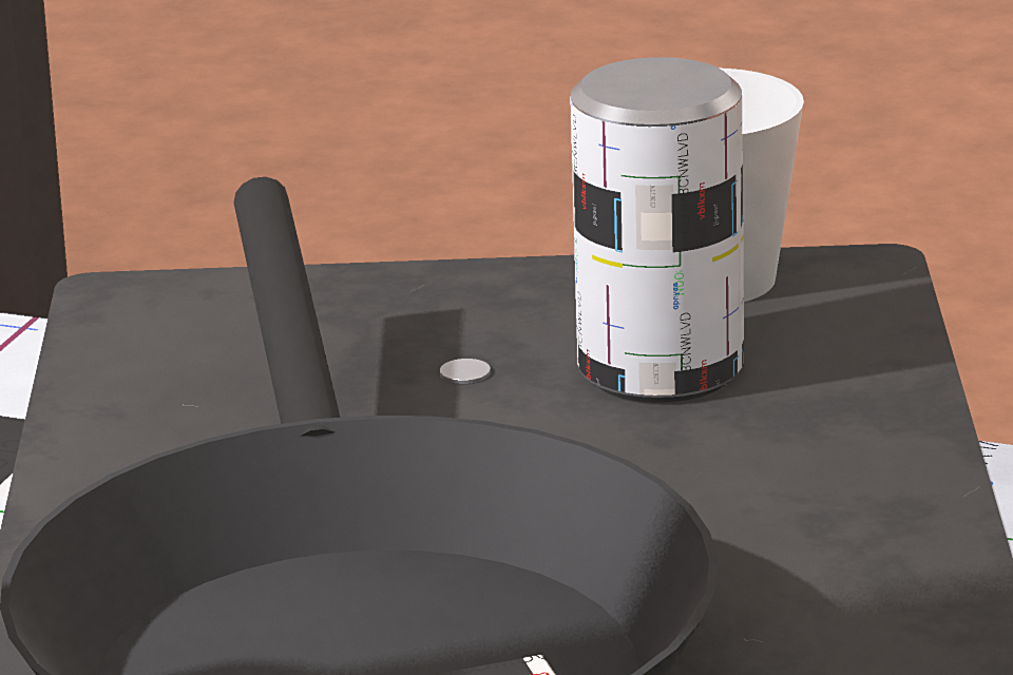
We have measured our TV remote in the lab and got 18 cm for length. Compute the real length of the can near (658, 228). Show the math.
Depth ≈ 150.7 cm
Edges: (656, 57), (658, 401)
Apparent size = √((658 - 656)² + (401 - 57)²) = 344 px
Focal length ≈ 3870 px
True size = depth × apparent size / focal length = 150.7 × 344 / 3870 = 13.4 cm
